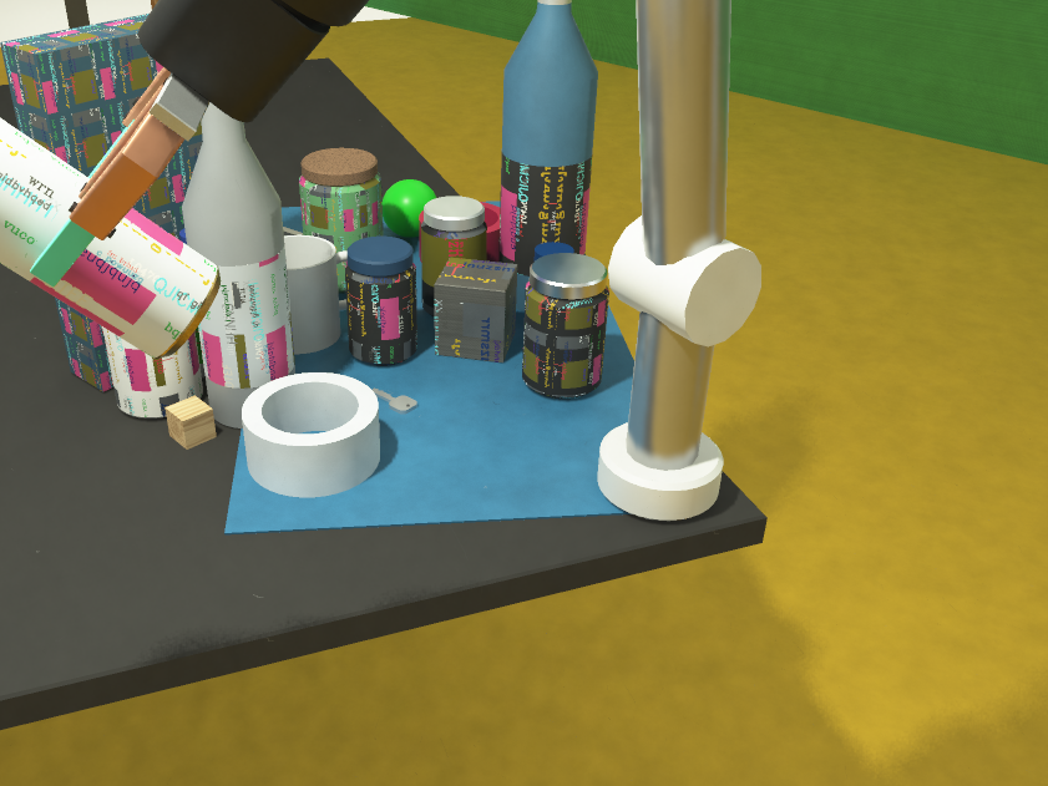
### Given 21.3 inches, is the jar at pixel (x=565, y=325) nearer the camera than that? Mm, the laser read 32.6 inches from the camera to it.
nope

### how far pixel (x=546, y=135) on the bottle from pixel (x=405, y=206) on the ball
around 9.5 inches

